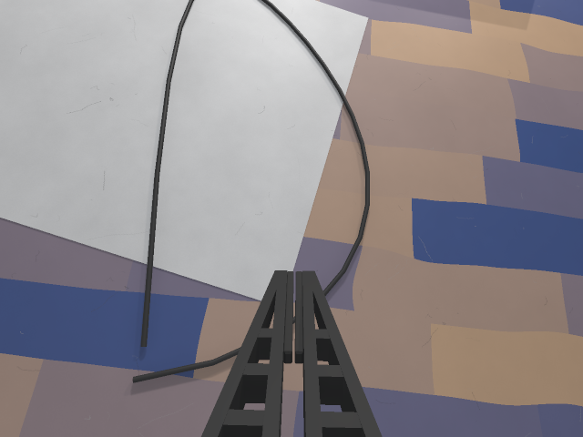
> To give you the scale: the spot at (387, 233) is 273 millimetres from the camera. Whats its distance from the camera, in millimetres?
273 millimetres.
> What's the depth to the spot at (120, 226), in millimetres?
248 millimetres.
